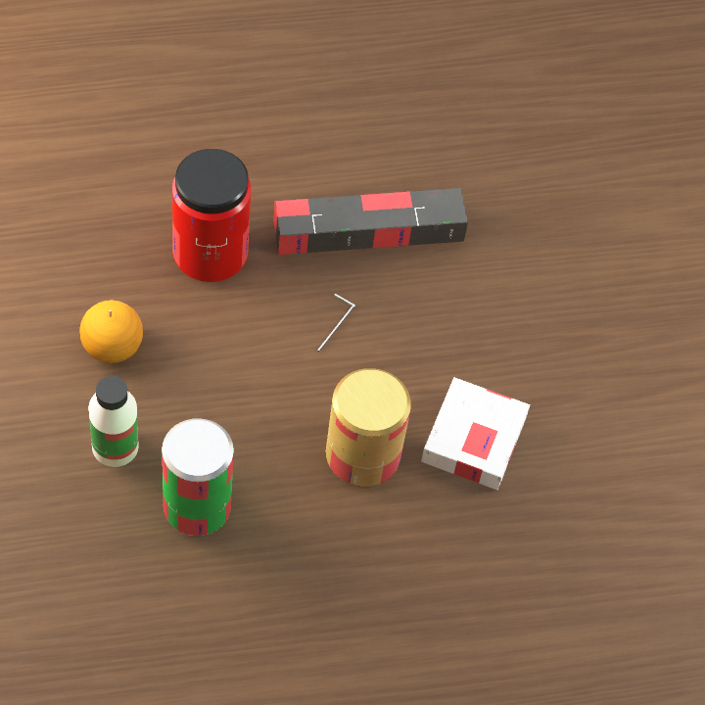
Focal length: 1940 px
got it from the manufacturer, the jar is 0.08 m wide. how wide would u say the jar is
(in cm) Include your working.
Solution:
Real span = 8.0 cm (given)
There's nothing to calculate: the width is 8.0 cm.
